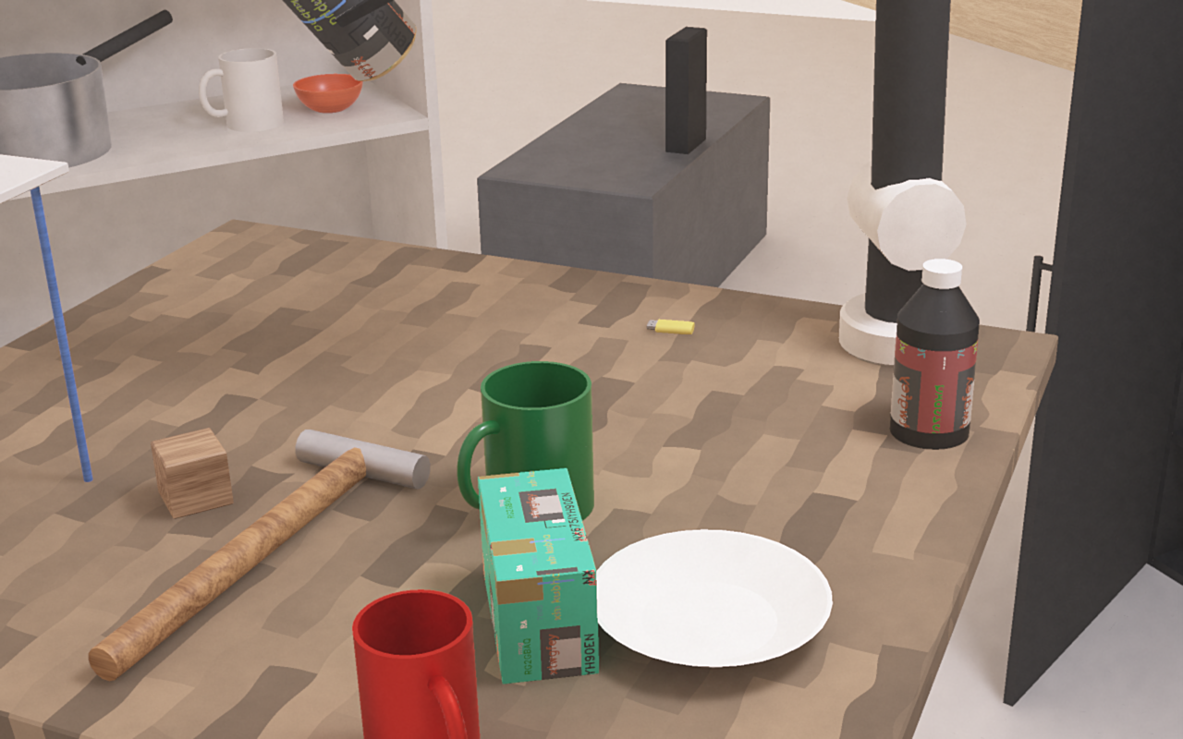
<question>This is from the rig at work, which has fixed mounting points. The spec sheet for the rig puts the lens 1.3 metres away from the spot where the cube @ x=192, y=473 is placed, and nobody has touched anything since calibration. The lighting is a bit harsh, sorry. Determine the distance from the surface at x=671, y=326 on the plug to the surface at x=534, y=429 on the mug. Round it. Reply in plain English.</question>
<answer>The 3D distance between the surface at x=671, y=326 on the plug and the surface at x=534, y=429 on the mug comes to 0.42 metres.</answer>
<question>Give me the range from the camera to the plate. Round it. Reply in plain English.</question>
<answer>Measured from the camera, the plate is 1.18 metres away.</answer>
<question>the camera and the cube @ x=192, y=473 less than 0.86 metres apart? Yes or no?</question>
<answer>no</answer>
